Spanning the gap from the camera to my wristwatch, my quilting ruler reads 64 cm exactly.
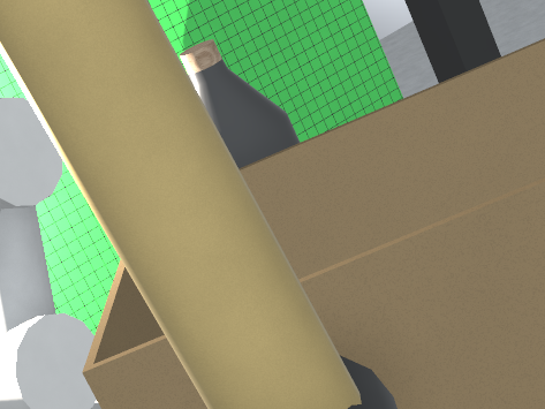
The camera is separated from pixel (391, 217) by 105.2 cm.
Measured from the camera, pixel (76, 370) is 116.5 cm away.
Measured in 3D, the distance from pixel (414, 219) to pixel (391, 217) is 1.8 cm.
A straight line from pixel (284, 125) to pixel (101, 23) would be 47.8 cm long.
